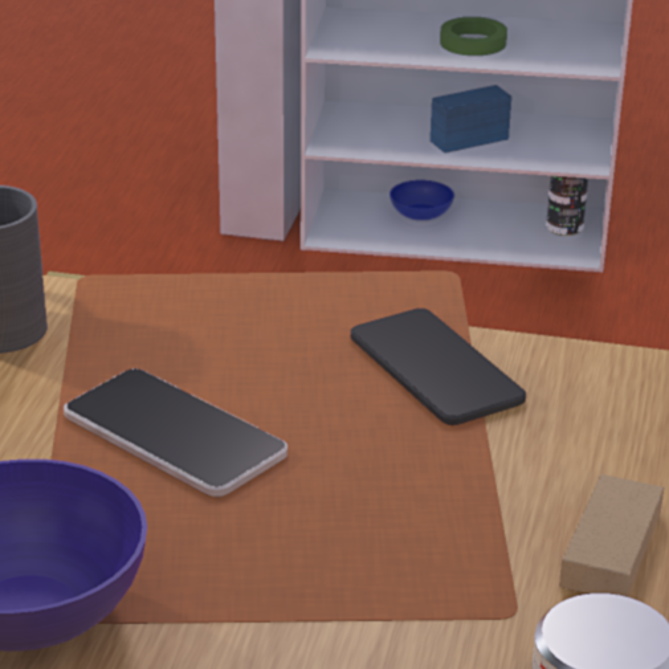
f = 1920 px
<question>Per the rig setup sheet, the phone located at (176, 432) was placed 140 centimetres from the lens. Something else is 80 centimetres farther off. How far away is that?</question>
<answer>220 centimetres</answer>
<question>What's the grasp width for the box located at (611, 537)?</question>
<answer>4.9 centimetres</answer>
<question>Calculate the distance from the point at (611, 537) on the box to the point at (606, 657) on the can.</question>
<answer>14 centimetres</answer>
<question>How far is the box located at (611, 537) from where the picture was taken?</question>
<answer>126.9 centimetres</answer>
